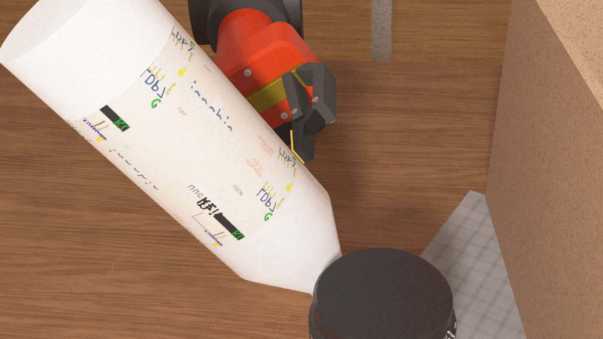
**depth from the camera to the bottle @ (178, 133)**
34.6 centimetres

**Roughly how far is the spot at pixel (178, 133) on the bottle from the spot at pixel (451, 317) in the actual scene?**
17.5 centimetres

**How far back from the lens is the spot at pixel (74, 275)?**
60 centimetres

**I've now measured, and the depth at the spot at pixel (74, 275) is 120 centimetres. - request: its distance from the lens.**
120 centimetres

